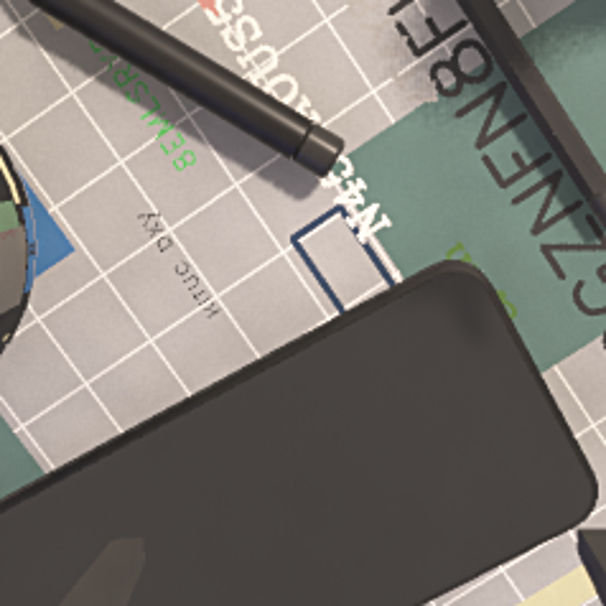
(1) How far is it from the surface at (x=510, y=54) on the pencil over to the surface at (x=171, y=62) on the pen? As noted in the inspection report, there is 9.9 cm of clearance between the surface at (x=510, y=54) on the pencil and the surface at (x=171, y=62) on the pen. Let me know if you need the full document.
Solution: It's 9.9 cm, as stated.
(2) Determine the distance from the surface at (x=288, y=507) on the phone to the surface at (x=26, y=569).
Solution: Straight line: 8.6 cm.
